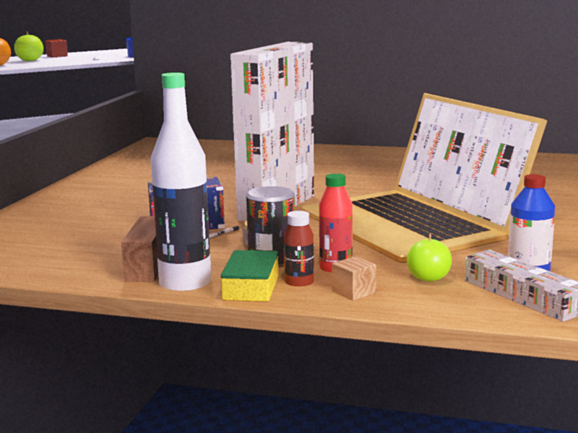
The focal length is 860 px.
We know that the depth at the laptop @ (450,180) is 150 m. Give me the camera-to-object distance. About 153.6 centimetres, going by the photo. Is 150 m a typo?
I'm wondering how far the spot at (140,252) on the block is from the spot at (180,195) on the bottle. 12 centimetres
